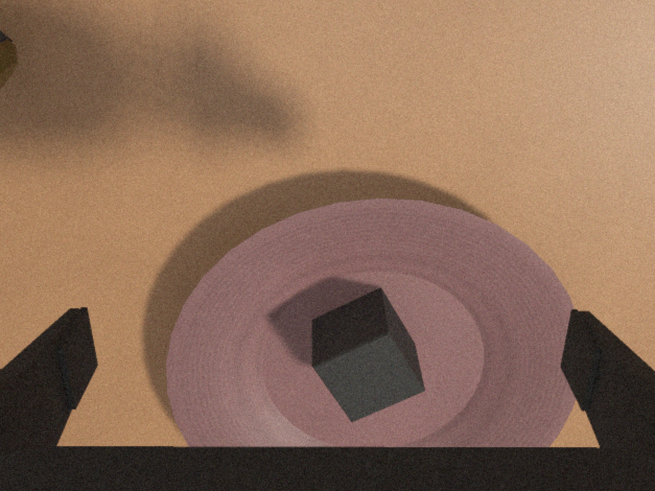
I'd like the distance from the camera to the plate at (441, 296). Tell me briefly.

9 inches, roughly.

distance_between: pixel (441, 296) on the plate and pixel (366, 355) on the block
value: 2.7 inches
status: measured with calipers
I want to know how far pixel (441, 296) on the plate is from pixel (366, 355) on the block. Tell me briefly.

2.7 inches

